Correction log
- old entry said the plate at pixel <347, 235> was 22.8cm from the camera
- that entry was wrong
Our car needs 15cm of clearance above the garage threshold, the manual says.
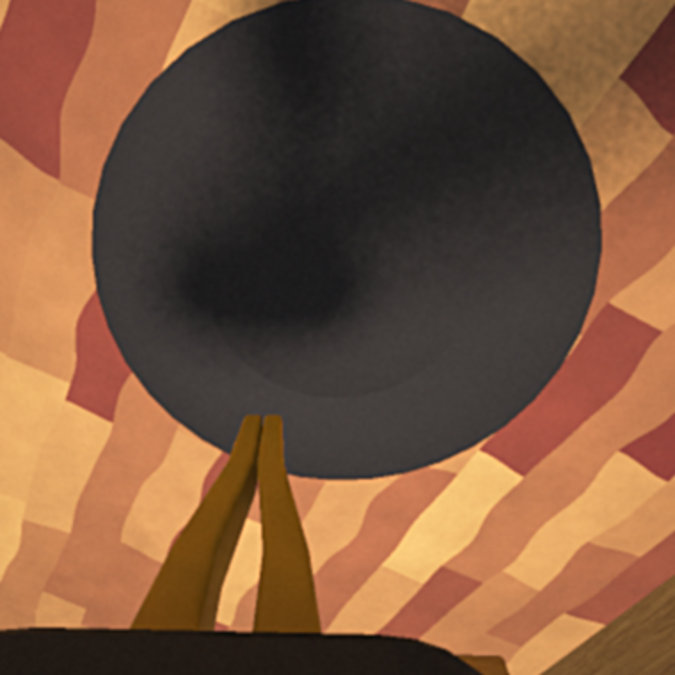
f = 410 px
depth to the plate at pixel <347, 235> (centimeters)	21.7
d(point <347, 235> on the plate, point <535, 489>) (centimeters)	22.4
